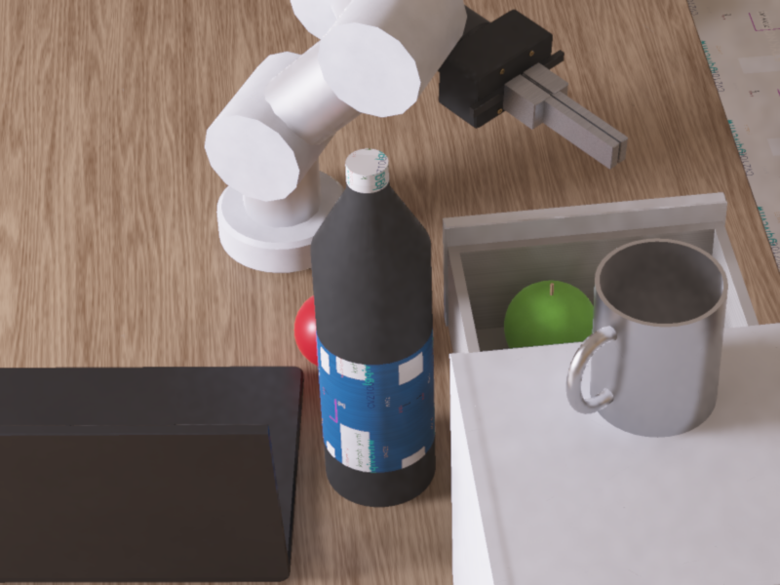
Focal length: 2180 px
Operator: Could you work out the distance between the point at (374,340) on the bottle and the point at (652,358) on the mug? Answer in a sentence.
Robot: I get 0.27m.
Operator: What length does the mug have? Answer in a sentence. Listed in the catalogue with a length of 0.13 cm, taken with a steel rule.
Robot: I think there's been a mix-up: it looks like 0.13m, not 0.13 cm.
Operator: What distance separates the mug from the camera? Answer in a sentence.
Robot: I'd say 1.38m.
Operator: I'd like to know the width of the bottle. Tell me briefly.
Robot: About 0.09m.
